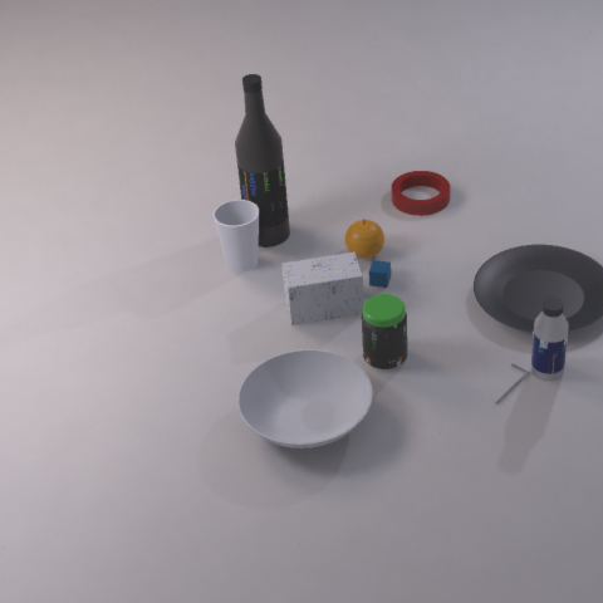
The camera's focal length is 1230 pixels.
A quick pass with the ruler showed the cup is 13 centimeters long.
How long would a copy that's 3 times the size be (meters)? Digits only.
0.39

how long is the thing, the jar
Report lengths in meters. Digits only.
0.13

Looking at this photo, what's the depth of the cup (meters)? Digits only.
2.22

